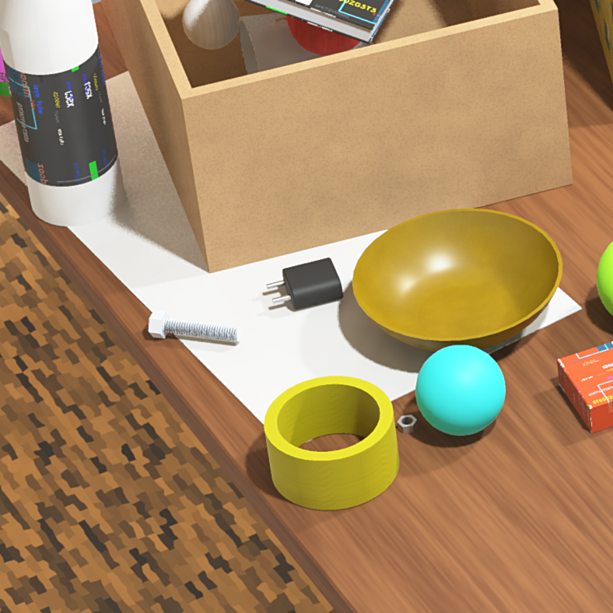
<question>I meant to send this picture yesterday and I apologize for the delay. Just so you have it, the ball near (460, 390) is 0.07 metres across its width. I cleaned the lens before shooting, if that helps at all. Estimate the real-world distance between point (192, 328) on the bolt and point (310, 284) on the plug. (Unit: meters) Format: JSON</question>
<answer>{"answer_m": 0.1}</answer>
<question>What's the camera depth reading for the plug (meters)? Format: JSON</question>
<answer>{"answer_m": 3.3}</answer>
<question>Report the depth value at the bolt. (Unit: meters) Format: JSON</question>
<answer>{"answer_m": 3.27}</answer>
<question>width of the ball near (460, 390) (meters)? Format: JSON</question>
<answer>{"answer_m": 0.07}</answer>
